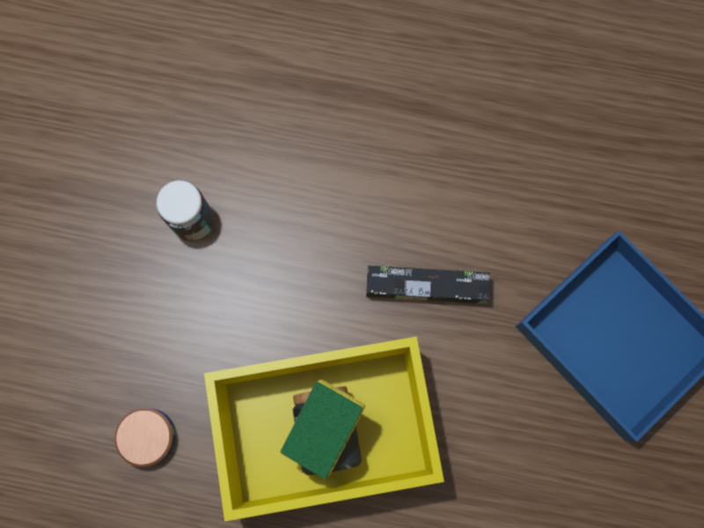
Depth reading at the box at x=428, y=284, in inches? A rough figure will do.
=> 49 inches
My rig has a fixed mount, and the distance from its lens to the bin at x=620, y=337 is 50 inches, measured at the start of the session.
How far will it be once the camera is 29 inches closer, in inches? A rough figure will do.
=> 21 inches
